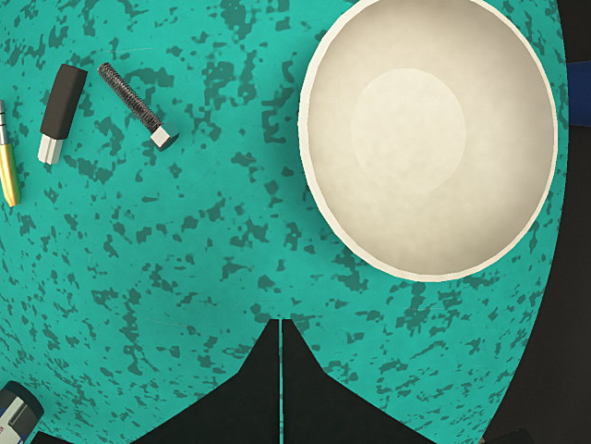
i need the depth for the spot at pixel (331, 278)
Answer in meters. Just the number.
0.166
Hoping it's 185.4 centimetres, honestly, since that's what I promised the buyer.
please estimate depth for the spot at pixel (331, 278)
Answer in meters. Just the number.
0.166
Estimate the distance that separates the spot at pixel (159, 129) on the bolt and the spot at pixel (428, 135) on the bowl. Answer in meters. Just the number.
0.129
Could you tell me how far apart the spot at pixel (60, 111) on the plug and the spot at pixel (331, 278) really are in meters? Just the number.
0.172
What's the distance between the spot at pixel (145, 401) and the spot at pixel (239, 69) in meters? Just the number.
0.237
